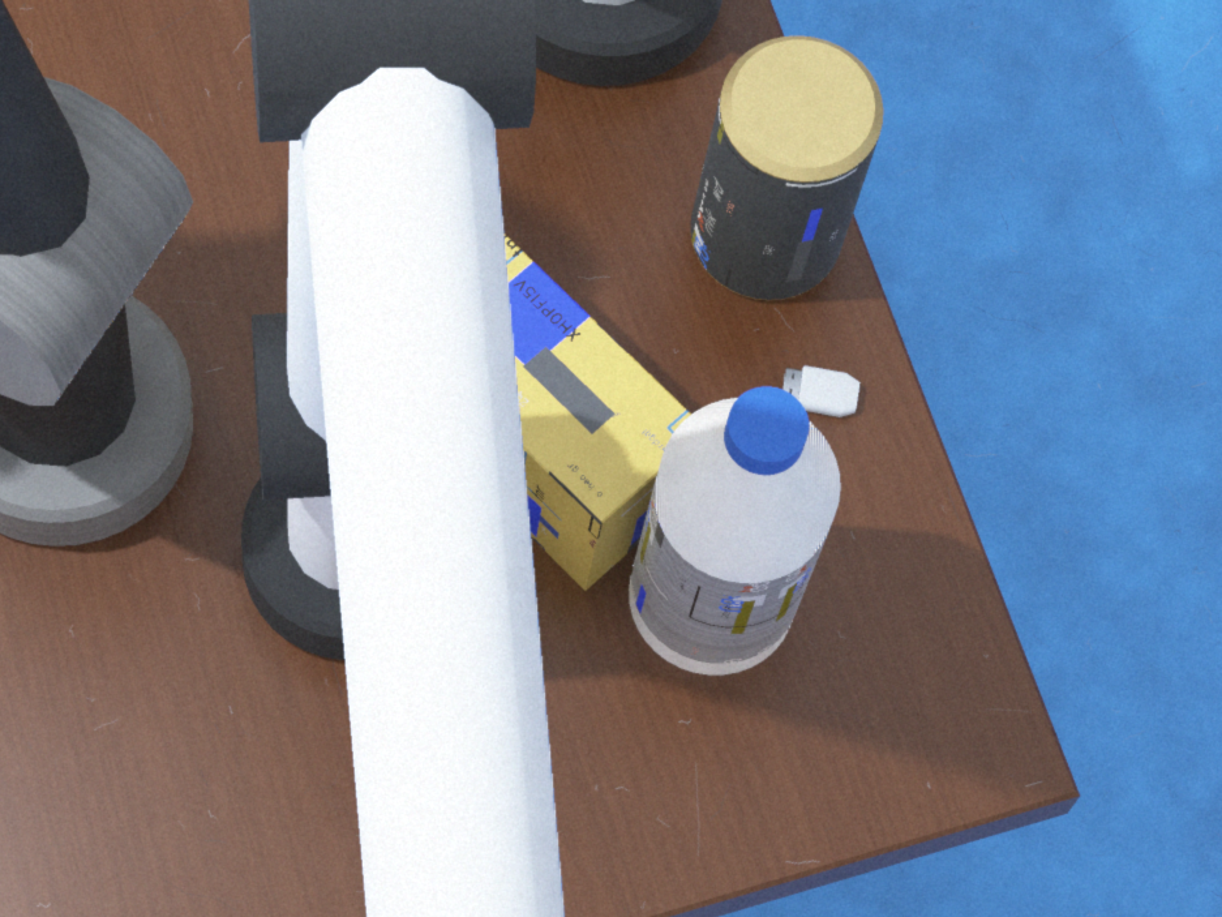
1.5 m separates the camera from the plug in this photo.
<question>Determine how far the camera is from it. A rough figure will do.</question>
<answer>1.5 m</answer>
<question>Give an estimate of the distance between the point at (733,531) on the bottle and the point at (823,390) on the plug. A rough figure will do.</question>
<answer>0.2 m</answer>
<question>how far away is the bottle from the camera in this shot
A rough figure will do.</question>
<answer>1.3 m</answer>
